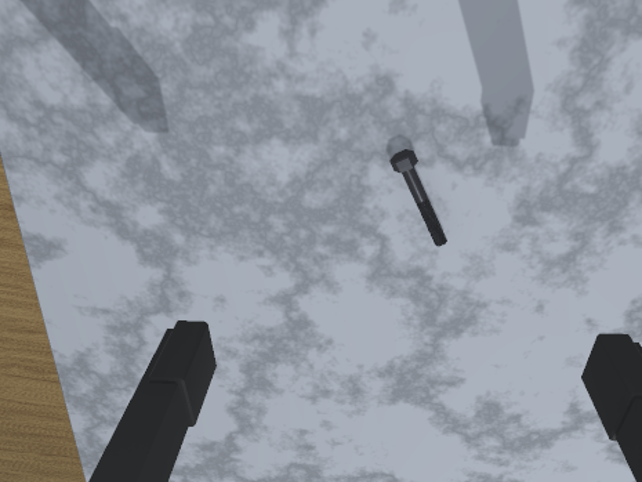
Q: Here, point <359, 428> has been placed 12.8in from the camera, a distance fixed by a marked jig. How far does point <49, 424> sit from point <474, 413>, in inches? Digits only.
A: 85.1
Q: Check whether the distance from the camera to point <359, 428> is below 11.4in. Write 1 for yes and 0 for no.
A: 0
